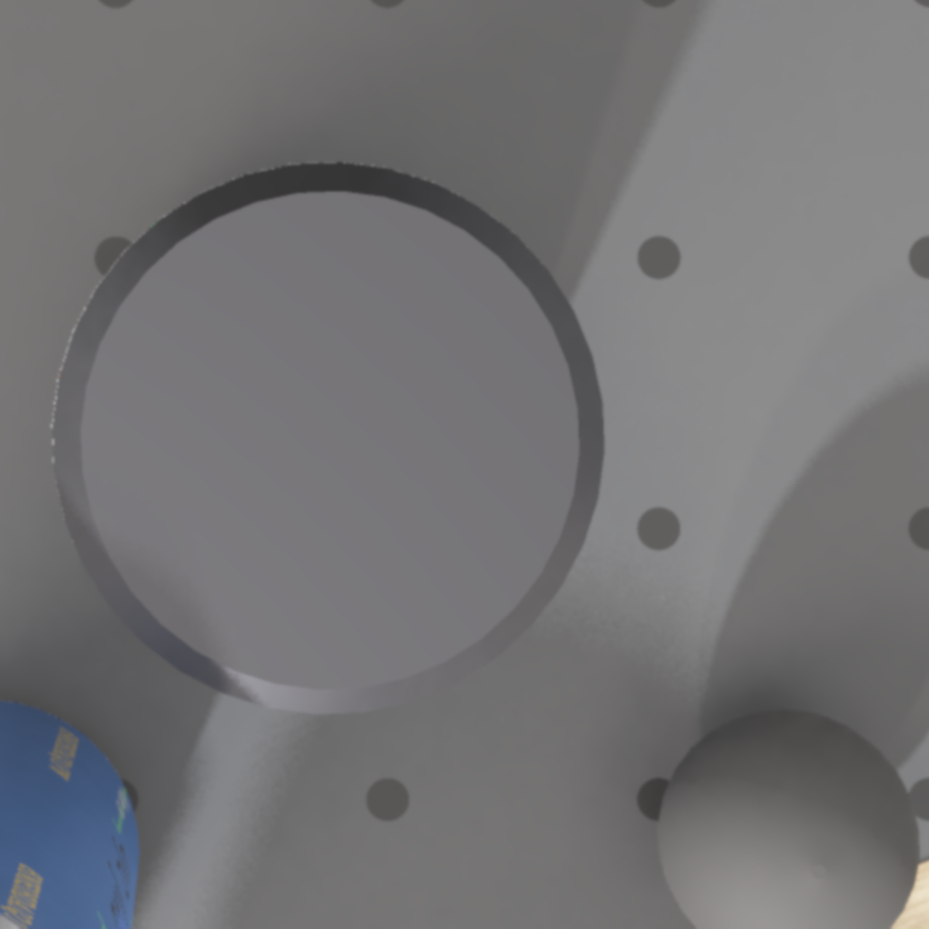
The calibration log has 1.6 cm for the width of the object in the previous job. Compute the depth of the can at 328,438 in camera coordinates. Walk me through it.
Actual size ~ 7.3 cm
Endpoints: (73, 542), (582, 333)
Size in the image = sqrt((582 - 73)**2 + (542 - 333)**2) = 550 px
Focal length ~ 2490 px
Depth = focal length * actual size / size in the image = 2490 * 7.3 / 550 = 33.0 cm
